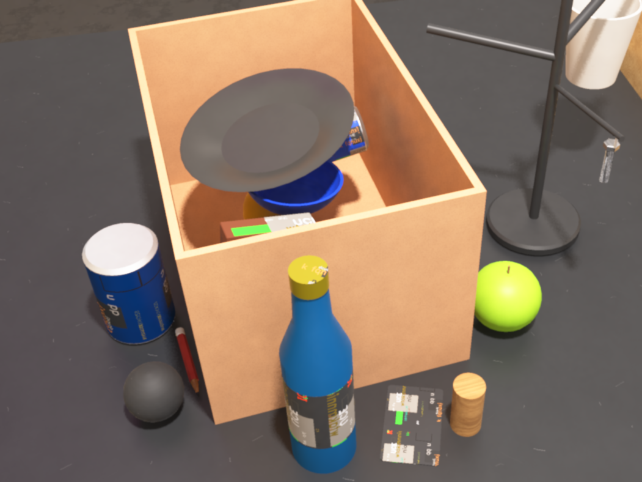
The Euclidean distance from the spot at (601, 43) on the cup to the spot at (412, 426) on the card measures 46.2 cm.
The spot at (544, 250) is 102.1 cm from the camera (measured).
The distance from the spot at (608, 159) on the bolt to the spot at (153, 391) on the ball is 50.6 cm.
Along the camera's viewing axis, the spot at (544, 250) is 102.1 cm out.
